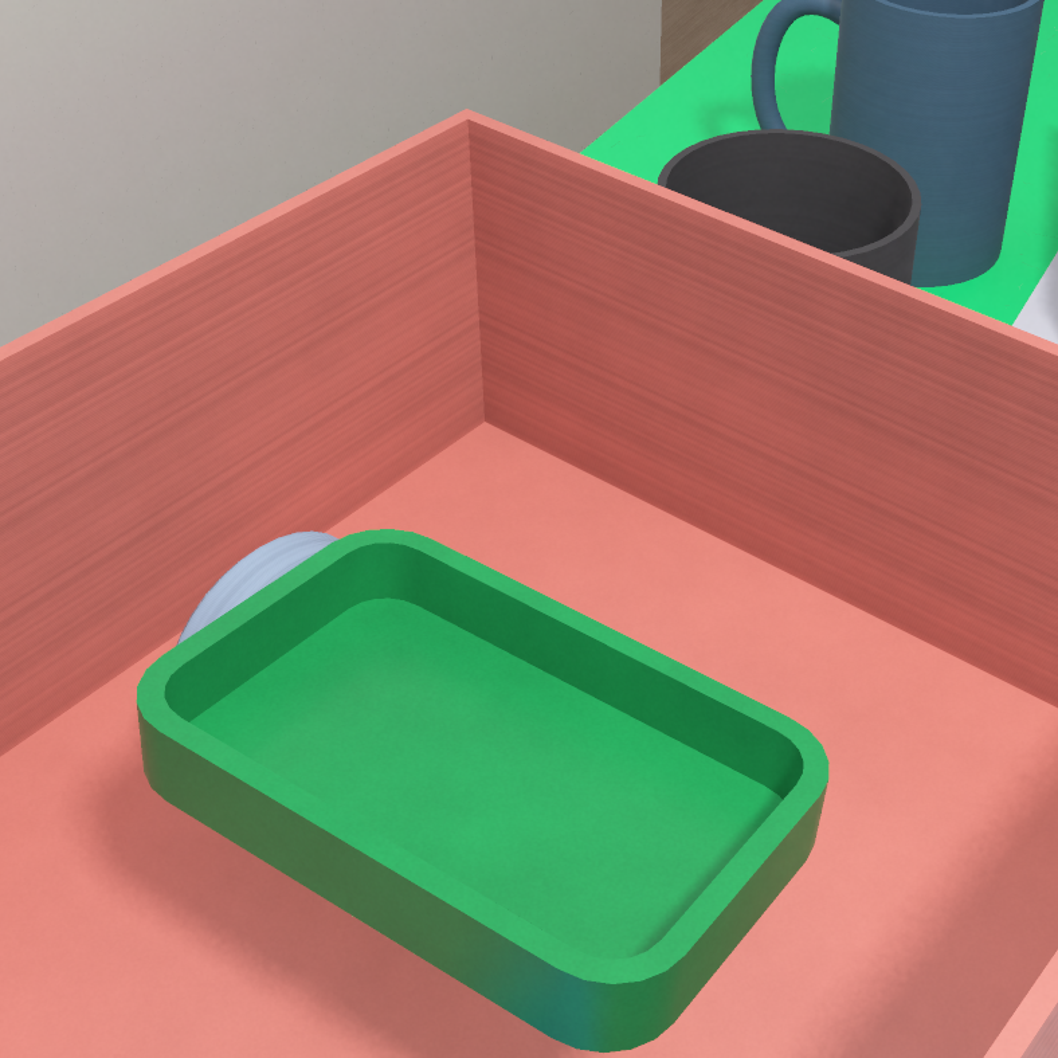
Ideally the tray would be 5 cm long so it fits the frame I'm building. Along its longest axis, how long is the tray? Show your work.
Depth ≈ 35.7 cm
Endpoints: (232, 608), (750, 927)
Size in the image = √((750 − 232)² + (927 − 608)²) = 608 px
Focal length ≈ 1700 px
Actual size = depth × size in the image / focal length = 35.7 × 608 / 1700 = 12.8 cm
